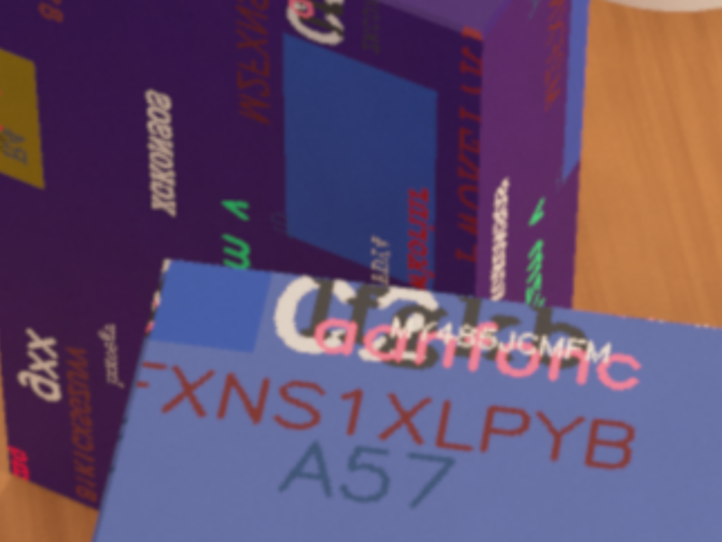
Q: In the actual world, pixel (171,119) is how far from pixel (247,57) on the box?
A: 26 millimeters
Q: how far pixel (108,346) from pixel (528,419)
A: 183 millimeters
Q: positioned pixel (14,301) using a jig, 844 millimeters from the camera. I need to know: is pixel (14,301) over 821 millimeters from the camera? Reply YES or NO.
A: YES
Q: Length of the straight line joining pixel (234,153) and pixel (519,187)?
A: 51 millimeters
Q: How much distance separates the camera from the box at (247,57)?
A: 759 millimeters
